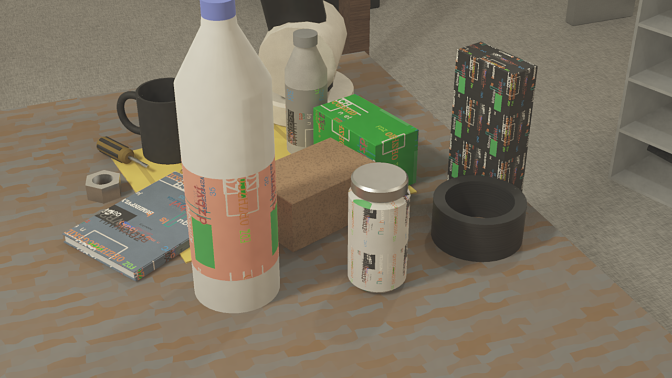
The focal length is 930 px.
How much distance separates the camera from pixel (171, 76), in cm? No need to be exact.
283cm.
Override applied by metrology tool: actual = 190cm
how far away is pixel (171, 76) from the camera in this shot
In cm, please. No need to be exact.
190cm.
